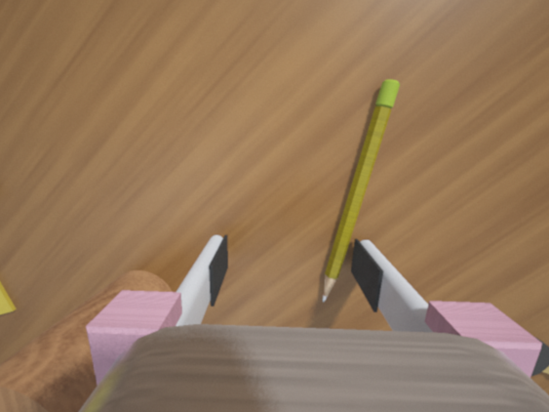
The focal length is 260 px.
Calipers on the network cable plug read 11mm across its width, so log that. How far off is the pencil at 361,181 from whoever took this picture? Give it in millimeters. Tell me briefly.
The camera is separated from the pencil at 361,181 by 132mm.
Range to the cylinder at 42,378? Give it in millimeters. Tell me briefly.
The depth of the cylinder at 42,378 is 88mm.
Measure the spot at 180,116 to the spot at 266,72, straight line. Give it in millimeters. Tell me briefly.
The straight-line distance between the spot at 180,116 and the spot at 266,72 is 50mm.
